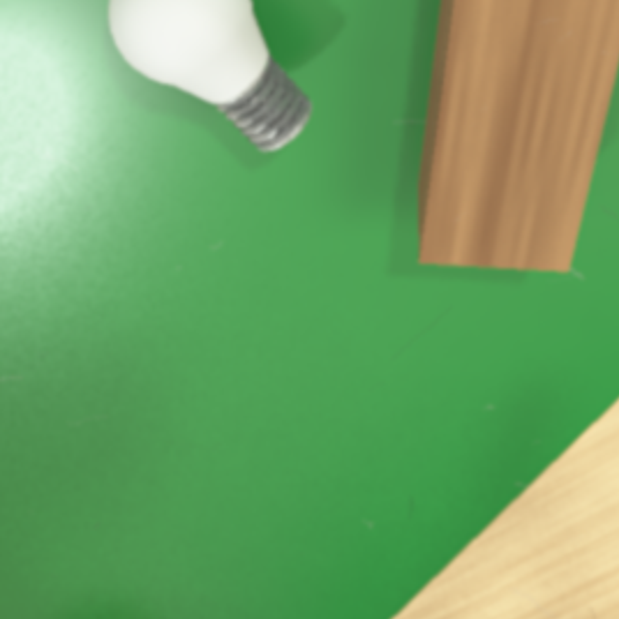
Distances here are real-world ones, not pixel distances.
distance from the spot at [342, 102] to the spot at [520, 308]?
around 0.07 metres
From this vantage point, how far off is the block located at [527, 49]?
around 0.211 metres
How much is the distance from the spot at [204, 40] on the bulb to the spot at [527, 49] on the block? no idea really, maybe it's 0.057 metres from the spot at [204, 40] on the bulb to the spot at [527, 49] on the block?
around 0.055 metres
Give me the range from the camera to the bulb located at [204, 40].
around 0.212 metres
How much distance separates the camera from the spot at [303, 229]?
around 0.273 metres
